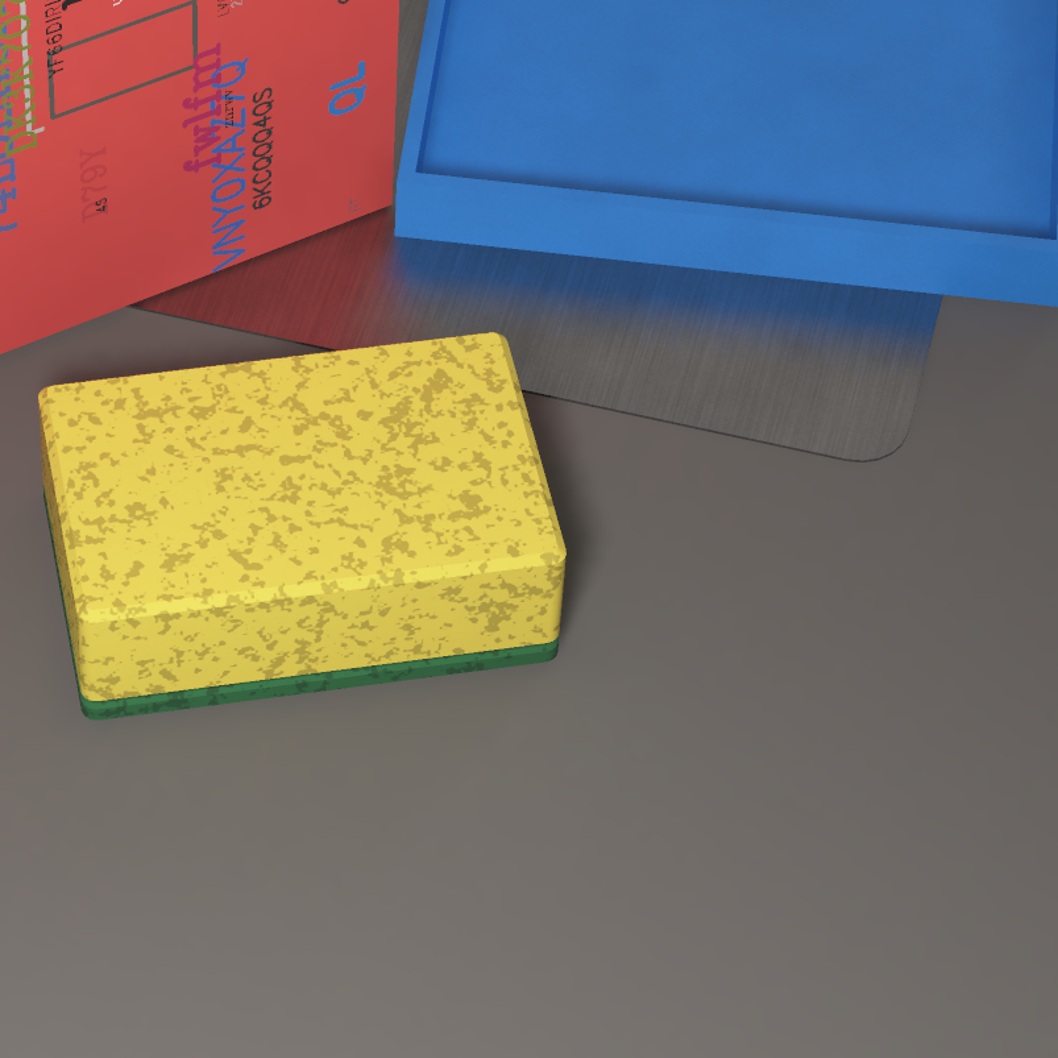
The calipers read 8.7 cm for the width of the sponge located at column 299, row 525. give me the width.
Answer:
8.7 cm wide.
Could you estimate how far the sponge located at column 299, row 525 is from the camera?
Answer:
Depth: 106.6 cm.
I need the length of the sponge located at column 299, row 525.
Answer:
It's 12.4 cm long.
